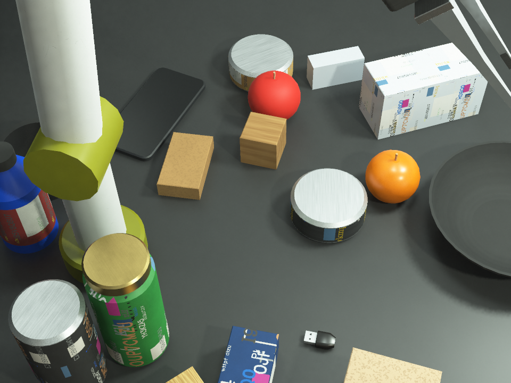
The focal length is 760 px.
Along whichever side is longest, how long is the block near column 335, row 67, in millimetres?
My estimate is 74 mm.
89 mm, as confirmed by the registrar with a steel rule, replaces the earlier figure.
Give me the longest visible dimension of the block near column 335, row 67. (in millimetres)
The answer is 89 mm.
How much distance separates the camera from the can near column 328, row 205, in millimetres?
The depth is 994 mm.
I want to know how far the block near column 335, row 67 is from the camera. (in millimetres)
1169 mm from the camera.
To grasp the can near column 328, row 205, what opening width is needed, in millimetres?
99 mm wide.
